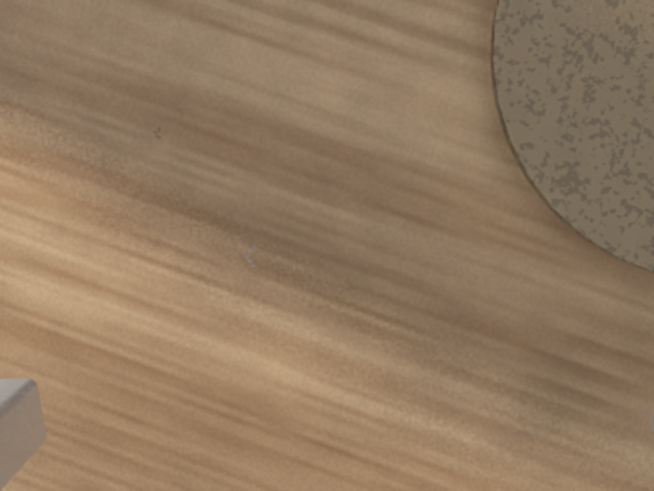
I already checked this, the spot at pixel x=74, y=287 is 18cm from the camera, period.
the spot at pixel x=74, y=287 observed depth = 18cm
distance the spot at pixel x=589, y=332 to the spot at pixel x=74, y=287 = 16.3cm
